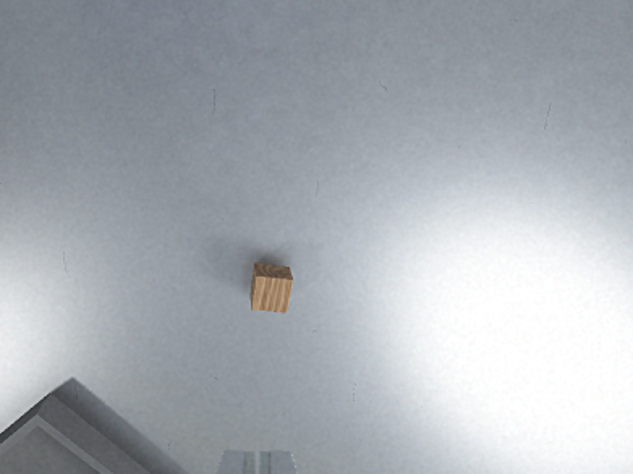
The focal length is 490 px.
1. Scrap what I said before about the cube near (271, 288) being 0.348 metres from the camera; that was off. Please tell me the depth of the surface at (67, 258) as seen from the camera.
Estimated at 0.354 metres.
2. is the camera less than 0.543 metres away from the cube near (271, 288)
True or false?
true
